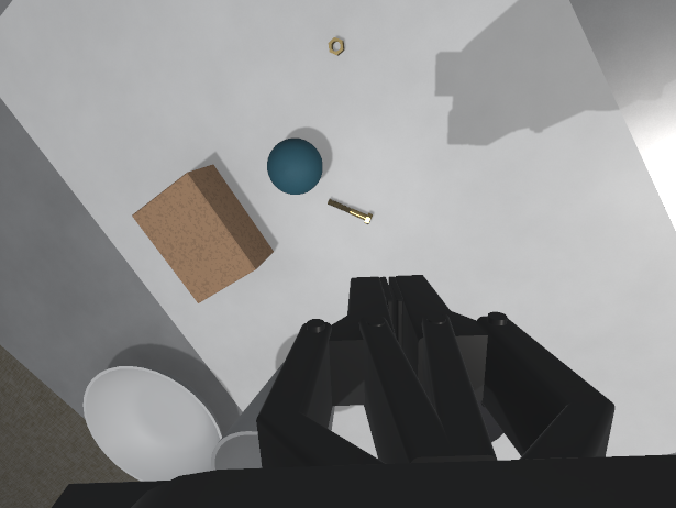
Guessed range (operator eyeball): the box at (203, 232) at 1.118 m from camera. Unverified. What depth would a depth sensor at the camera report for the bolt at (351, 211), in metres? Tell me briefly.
It's 0.305 m away.
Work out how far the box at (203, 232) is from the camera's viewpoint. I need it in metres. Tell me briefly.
0.3 m from the camera.
